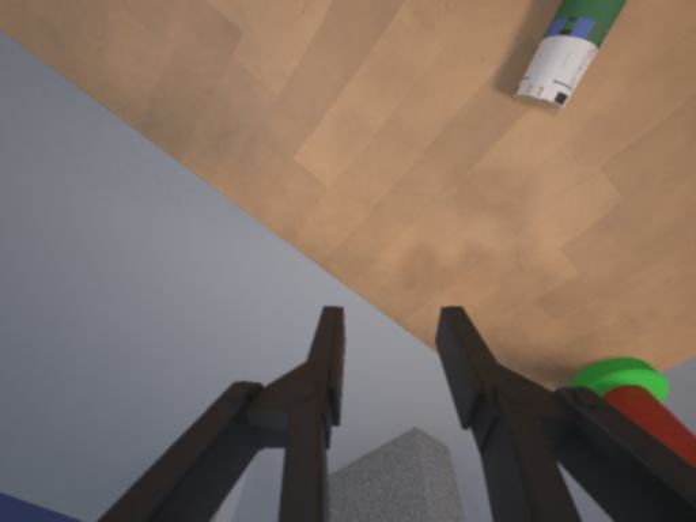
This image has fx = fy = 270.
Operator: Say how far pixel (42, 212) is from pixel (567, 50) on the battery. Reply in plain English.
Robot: Roughly 157.8 centimetres in a straight line.
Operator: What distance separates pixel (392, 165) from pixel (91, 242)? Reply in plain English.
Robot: My estimate is 136.9 centimetres.
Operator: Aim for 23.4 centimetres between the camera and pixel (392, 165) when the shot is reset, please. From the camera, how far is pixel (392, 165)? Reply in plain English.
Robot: Roughly 23.2 centimetres from the viewpoint.
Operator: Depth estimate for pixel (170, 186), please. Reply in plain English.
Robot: Close to 94.5 centimetres.
